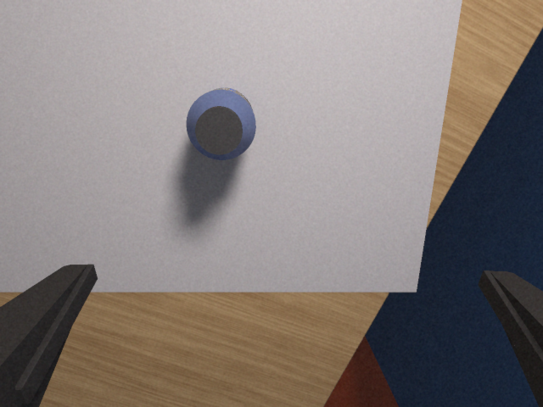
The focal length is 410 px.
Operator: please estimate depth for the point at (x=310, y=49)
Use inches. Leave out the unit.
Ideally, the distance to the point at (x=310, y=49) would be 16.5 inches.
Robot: 13.7
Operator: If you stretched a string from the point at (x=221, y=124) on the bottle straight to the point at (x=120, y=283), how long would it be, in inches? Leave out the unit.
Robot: 8.7
